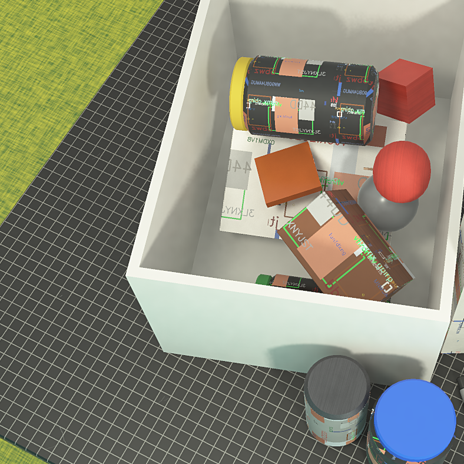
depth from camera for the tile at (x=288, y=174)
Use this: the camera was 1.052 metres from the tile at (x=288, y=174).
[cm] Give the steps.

Distance ≈ 105.2 cm (given)
No estimate is needed, so the answer is 105.2 cm.
